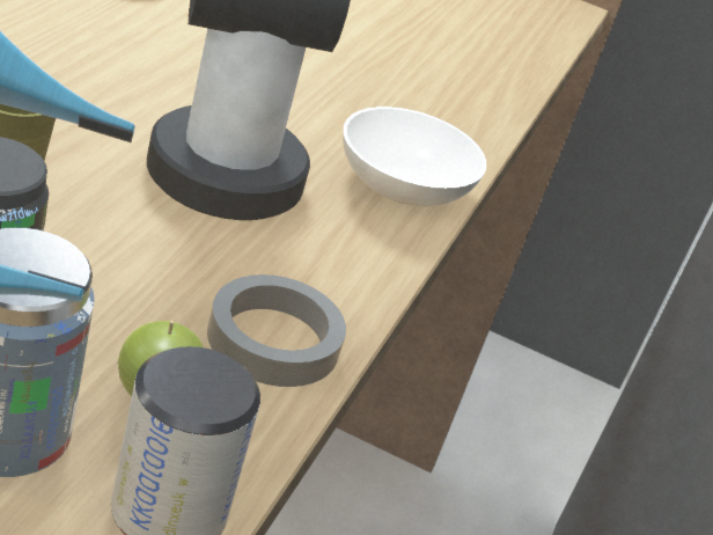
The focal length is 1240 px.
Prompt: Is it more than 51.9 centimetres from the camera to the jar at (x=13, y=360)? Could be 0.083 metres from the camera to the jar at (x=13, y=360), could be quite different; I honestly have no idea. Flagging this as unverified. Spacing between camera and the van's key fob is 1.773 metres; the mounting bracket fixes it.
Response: yes

